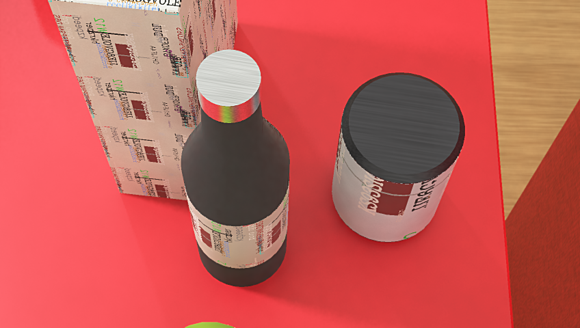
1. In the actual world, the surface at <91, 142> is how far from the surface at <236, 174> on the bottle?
about 22 centimetres
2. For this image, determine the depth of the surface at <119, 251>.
about 65.8 centimetres
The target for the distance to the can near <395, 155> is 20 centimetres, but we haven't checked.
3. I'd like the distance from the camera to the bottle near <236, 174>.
about 50.3 centimetres
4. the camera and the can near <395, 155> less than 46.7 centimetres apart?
no
